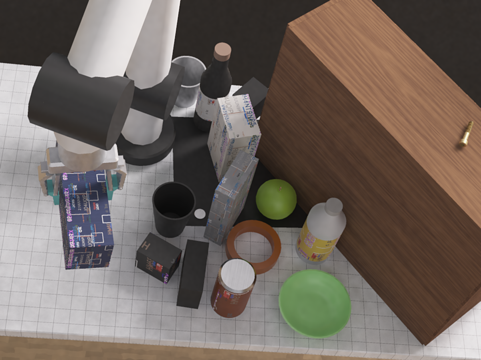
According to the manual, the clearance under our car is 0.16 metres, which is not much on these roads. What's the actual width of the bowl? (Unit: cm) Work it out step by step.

Depth ≈ 165.6 cm
Opposite edges: (288, 277), (341, 329)
Size in the image = √((341 − 288)² + (329 − 277)²) = 74 px
Focal length ≈ 910 px
Real size = depth × size in the image / focal length = 165.6 × 74 / 910 = 13.5 cm
